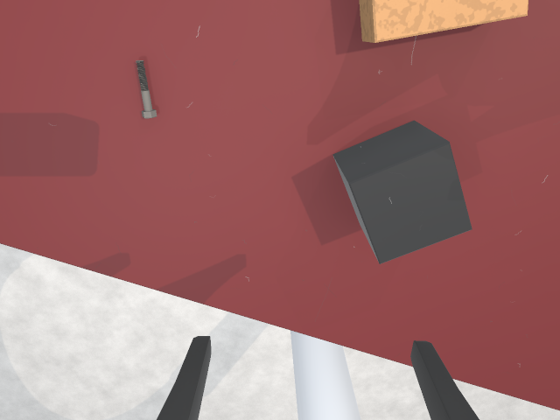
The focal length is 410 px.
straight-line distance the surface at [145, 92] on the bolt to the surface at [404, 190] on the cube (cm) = 13
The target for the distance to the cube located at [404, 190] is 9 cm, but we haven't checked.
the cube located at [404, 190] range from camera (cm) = 18
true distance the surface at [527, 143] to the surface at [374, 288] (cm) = 12
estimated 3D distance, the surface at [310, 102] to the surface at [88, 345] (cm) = 112
